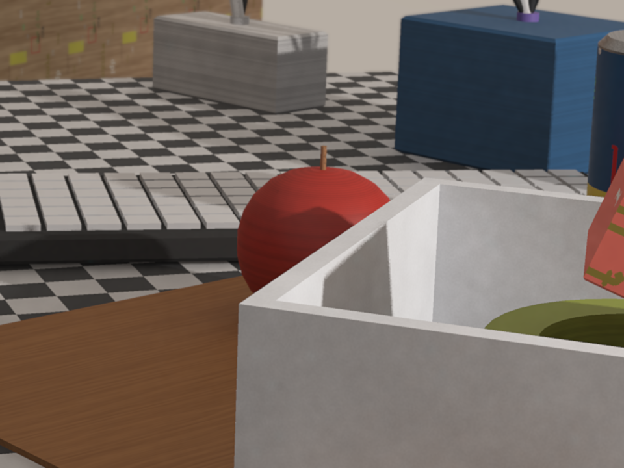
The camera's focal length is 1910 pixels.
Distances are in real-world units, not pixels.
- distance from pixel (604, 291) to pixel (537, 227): 3.6 centimeters.
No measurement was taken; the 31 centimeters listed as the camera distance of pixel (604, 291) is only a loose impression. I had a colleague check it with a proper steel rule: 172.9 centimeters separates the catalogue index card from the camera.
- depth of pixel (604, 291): 73.7 centimeters.
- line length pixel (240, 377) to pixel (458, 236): 19.2 centimeters.
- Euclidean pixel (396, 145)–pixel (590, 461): 65.1 centimeters.
